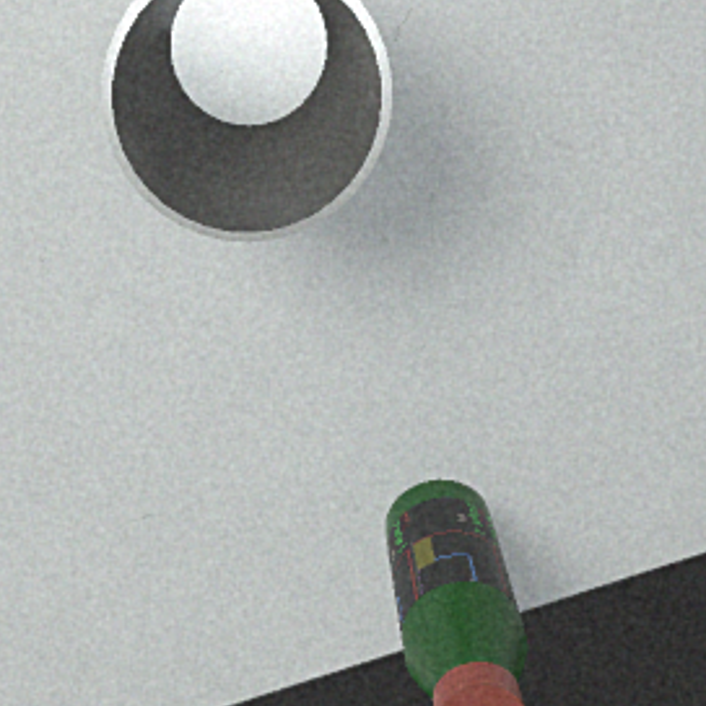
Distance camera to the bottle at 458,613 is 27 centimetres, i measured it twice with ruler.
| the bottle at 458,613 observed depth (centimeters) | 27 |
